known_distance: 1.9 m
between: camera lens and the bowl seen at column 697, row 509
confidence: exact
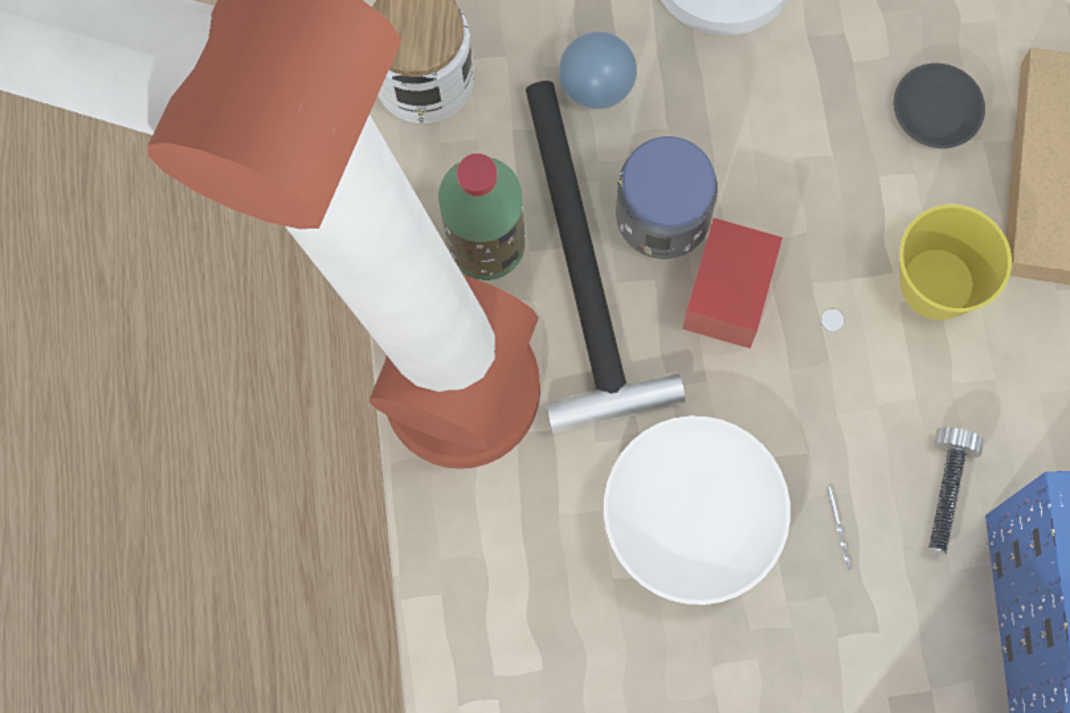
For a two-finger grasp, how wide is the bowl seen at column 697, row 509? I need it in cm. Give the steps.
Distance from the camera: about 190.0 cm (given)
Opposite edges: (604, 510), (789, 510)
Apparent size = 789 - 604 = 185 px
Focal length: about 1860 px
Actual size = distance from the camera * apparent size / focal length = 190.0 * 185 / 1860 = 18.9 cm
